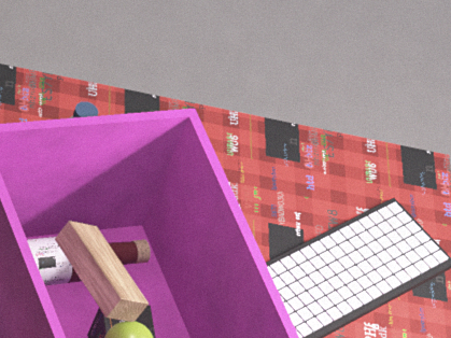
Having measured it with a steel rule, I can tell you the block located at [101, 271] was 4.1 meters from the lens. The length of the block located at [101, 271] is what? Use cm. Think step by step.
Distance ≈ 410.0 cm, as given
Endpoints: (68, 221), (133, 320)
Size in pixels = √((133 − 68)² + (320 − 221)²) = 118 px
Focal length ≈ 2440 px
True size = distance × size in pixels ÷ focal length = 410.0 × 118 ÷ 2440 = 19.8 cm
